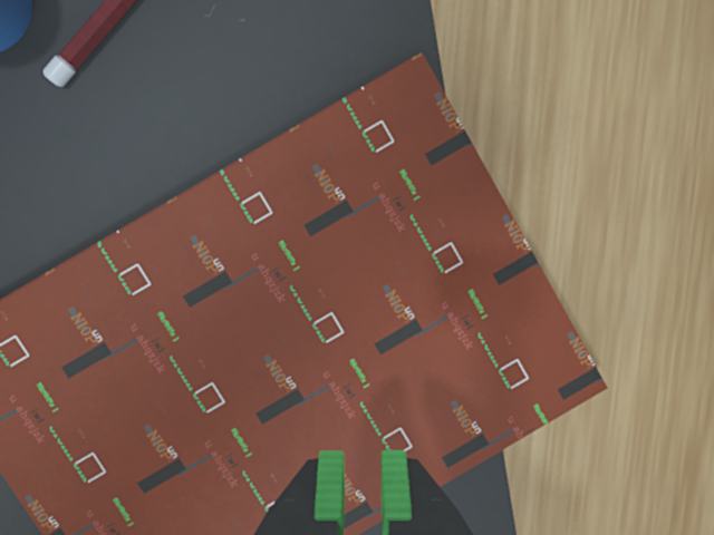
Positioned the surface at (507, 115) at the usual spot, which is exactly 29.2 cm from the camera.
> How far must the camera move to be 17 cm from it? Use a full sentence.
It works out to 12.2 cm.
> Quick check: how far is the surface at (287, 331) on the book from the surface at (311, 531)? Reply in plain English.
Straight-line distance, the surface at (287, 331) on the book to the surface at (311, 531): 15.4 cm.
